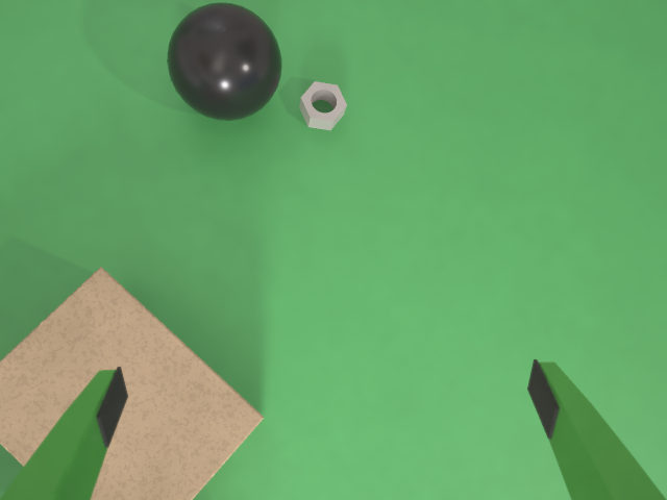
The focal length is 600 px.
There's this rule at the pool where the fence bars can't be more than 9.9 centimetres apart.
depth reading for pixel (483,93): 41 centimetres
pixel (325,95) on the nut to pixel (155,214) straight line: 13.2 centimetres
